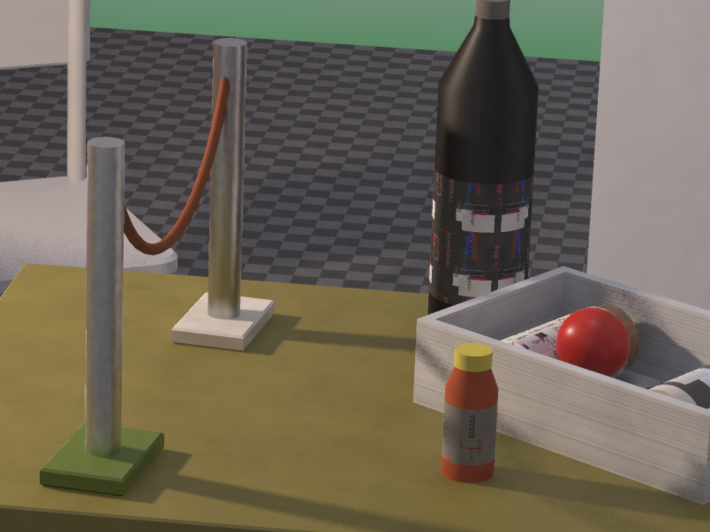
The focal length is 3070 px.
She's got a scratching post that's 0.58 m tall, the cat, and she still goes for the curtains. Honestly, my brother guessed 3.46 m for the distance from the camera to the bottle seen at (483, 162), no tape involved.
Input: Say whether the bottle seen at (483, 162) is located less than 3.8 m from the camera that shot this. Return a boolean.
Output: true
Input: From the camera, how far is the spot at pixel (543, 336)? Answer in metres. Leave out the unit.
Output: 2.57
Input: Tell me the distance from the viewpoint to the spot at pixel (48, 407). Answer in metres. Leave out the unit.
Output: 2.55
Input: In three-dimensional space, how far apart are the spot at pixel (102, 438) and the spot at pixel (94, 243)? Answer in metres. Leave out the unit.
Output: 0.16
